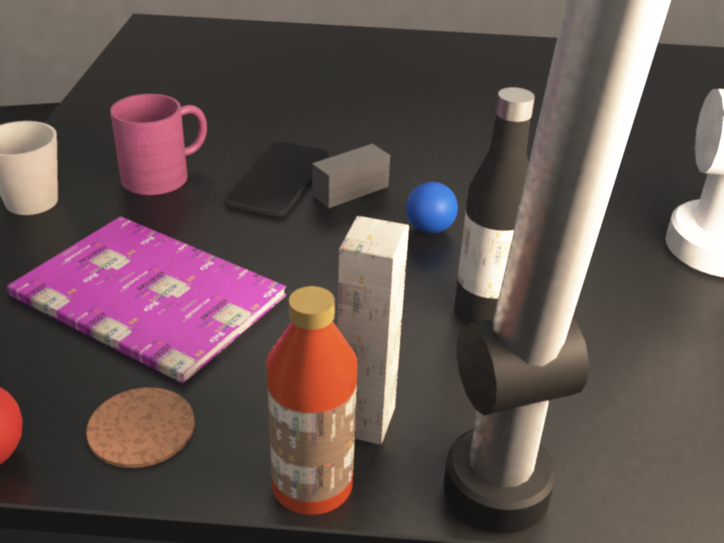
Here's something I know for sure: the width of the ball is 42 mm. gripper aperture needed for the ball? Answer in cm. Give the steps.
Real size: about 4.2 cm (your figure)
No estimate is needed, so the answer is 4.2 cm.
